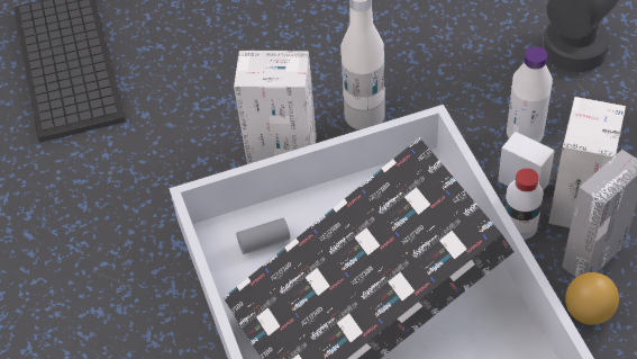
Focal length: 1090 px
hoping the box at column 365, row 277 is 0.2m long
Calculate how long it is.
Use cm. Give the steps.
Distance ≈ 131.2 cm
Opposite edges: (262, 358), (467, 194)
Size in pixels = √((467 - 262)² + (358 - 194)²) = 263 px
True size = distance · size in pixels / focal length = 131.2 · 263 / 1090 = 31.7 cm
